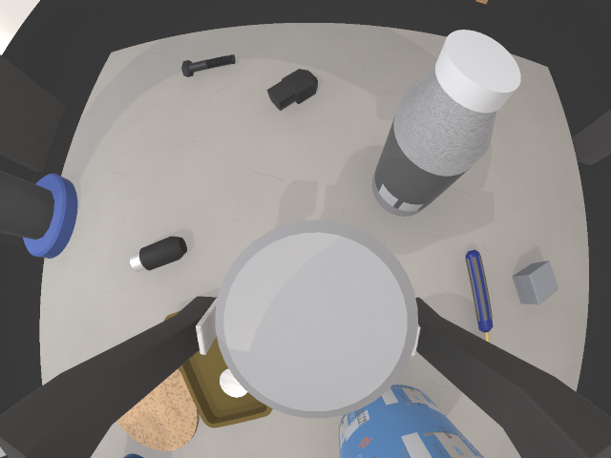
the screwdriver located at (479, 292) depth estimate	17.7 centimeters.
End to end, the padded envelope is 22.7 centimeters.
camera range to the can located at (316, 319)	6.6 centimeters.
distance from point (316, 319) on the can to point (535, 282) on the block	18.9 centimeters.
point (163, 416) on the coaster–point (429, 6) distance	199.3 centimeters.
